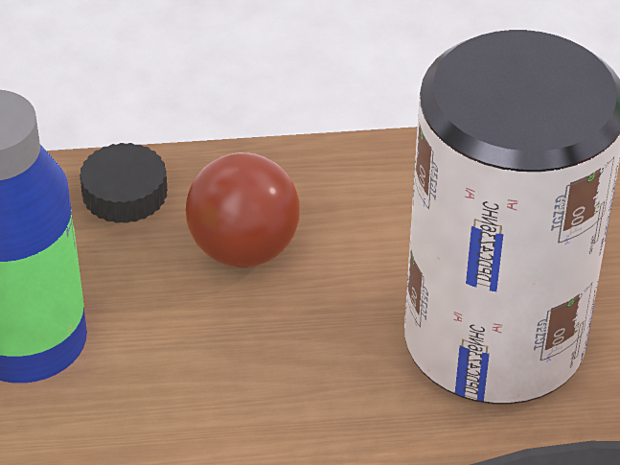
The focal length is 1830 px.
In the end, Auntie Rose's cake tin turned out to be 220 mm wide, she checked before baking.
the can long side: 132 mm
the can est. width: 64 mm
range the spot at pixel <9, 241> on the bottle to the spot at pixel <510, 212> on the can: 164 mm
